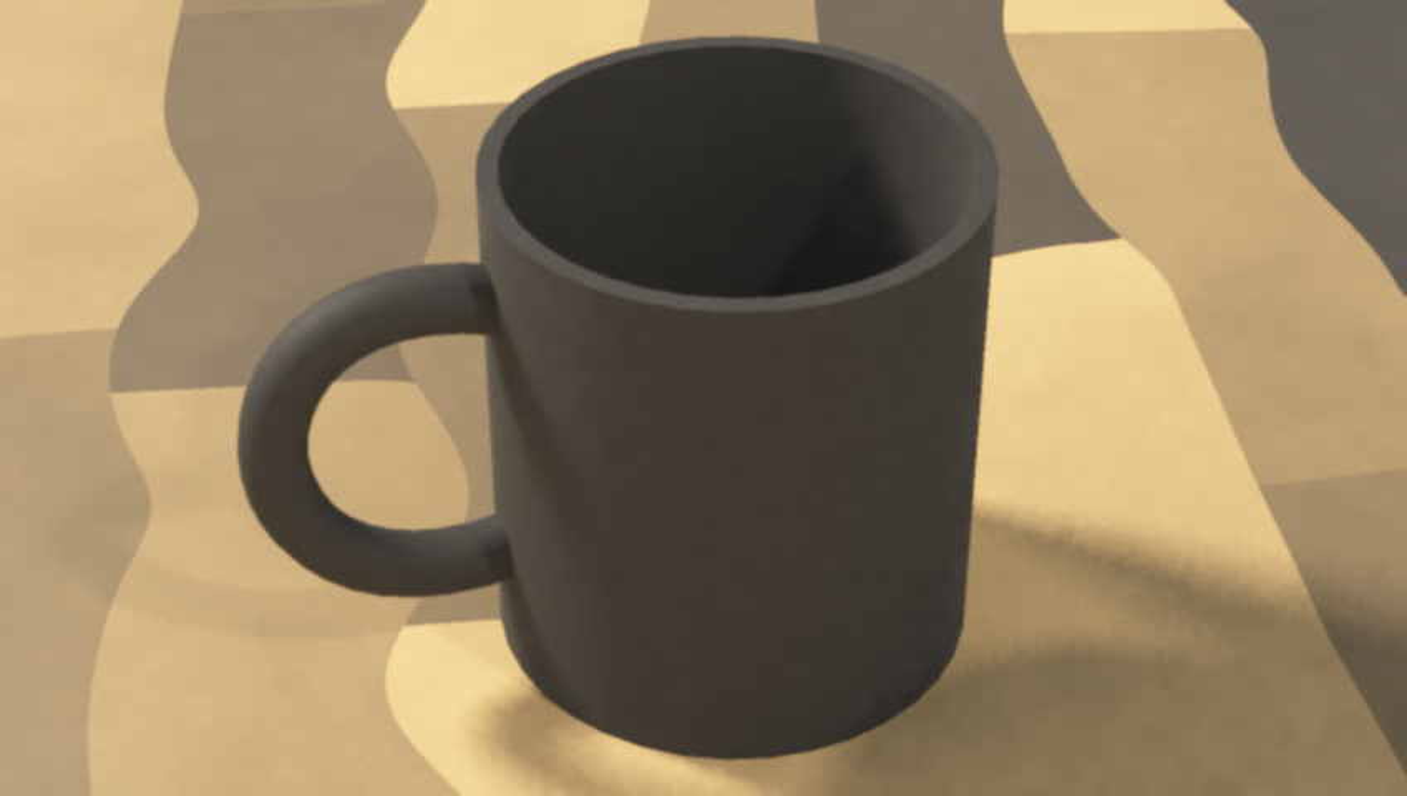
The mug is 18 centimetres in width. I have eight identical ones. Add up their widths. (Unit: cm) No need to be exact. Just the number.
144
